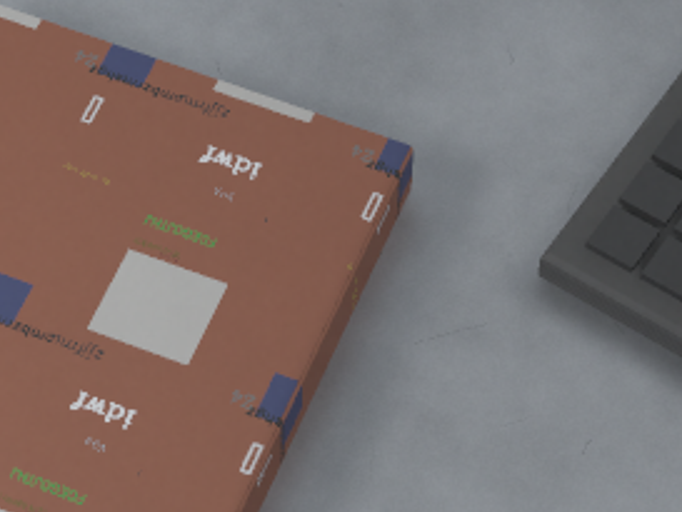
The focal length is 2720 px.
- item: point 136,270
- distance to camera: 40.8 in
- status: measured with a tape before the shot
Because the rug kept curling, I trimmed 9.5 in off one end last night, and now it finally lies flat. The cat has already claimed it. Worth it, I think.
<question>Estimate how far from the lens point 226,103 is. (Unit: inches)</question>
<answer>42.4 in</answer>
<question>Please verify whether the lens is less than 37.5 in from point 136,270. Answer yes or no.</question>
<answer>no</answer>
